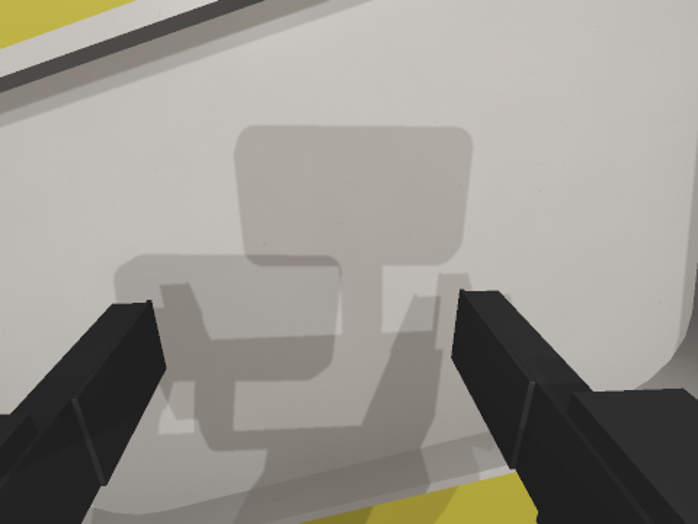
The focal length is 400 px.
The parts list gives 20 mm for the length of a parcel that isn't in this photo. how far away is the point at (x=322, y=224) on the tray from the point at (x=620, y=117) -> ~98 mm
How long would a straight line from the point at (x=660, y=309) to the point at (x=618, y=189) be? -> ~56 mm
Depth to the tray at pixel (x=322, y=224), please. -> ~133 mm
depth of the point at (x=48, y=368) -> ~143 mm
